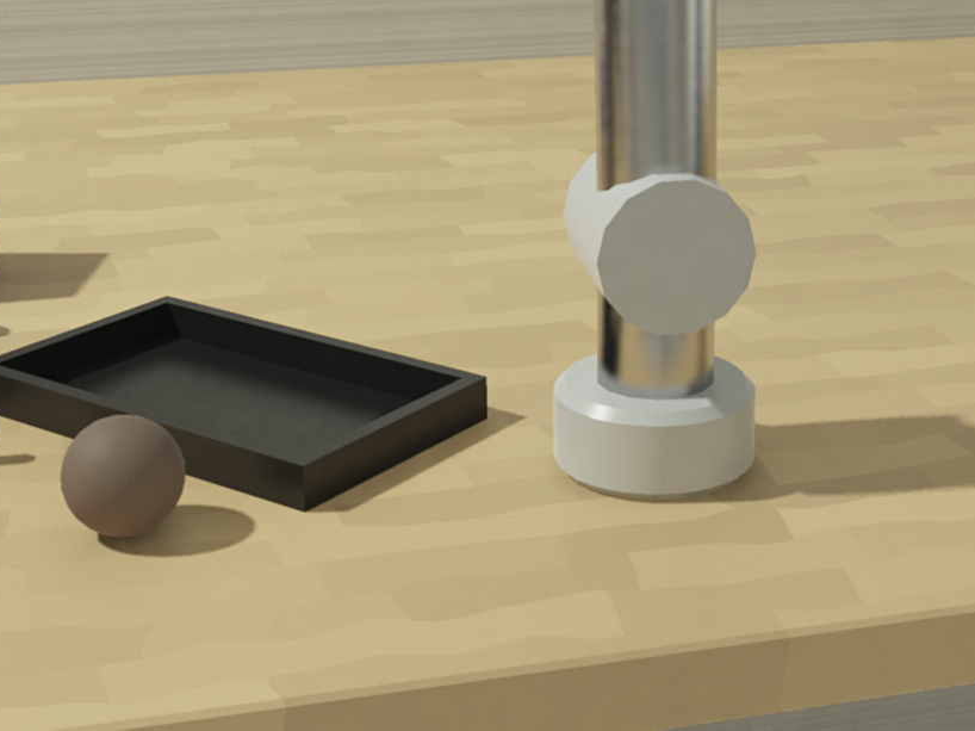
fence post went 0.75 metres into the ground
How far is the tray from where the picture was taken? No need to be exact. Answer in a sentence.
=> That's 0.82 metres.
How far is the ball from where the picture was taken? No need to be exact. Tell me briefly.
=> 0.67 metres.
